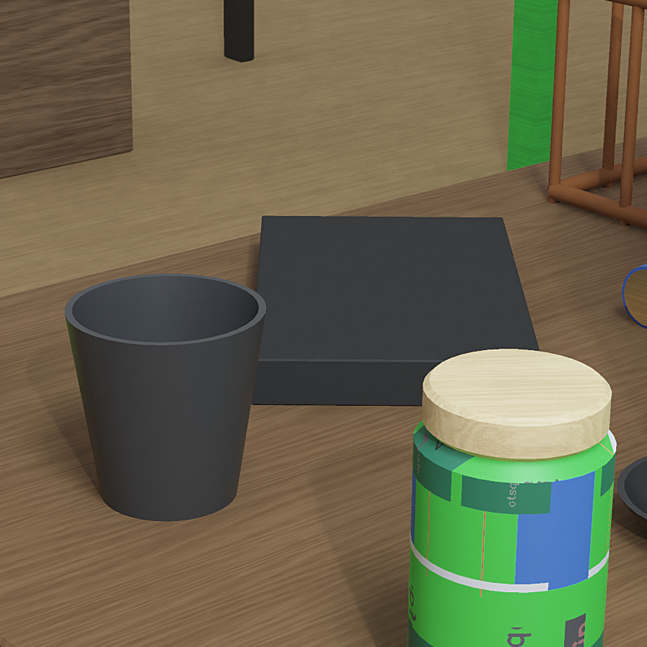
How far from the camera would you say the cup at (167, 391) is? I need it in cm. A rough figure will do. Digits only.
79
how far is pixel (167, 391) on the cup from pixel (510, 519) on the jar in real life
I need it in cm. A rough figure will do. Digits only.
20
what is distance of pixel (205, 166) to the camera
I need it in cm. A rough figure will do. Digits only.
350
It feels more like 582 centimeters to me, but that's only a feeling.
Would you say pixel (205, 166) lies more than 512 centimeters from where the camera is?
no
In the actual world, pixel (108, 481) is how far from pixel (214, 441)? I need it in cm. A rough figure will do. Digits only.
5
